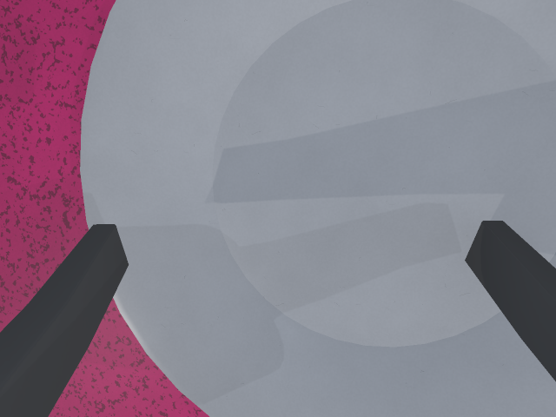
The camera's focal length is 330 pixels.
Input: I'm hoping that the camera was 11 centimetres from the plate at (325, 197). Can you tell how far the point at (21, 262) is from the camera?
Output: around 15.3 centimetres
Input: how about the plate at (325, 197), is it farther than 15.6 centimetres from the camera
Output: no
